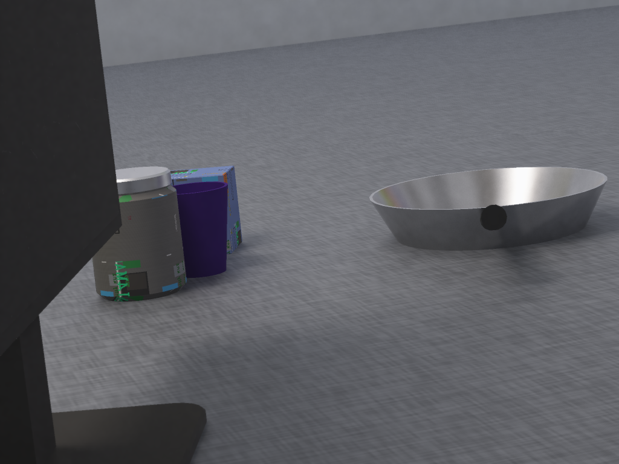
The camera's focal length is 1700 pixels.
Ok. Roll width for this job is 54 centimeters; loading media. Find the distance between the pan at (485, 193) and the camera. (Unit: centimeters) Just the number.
182.8
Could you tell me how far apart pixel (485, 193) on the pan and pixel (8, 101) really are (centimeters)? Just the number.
89.7
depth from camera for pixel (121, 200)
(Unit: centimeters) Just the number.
154.3
